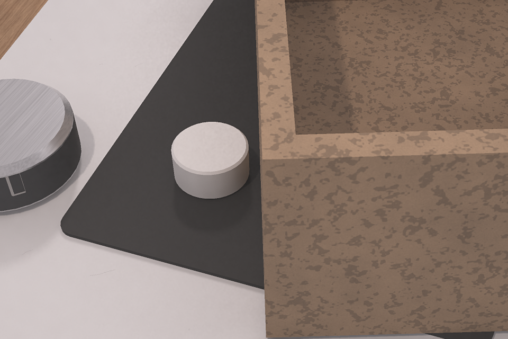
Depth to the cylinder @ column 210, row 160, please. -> 44 cm
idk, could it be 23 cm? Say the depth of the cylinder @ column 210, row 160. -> 44 cm
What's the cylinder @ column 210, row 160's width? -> 4 cm
